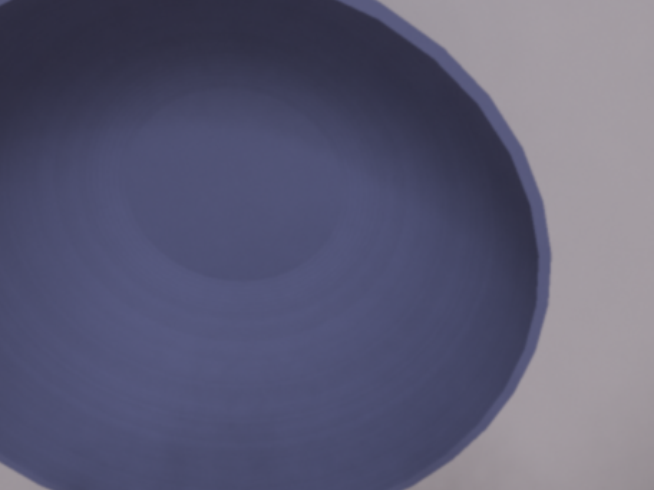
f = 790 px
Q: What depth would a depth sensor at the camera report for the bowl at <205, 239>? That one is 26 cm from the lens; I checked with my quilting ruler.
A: The camera sees the bowl at <205, 239> at a depth of 26 cm.
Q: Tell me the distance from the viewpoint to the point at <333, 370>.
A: The depth of the point at <333, 370> is 26.3 cm.
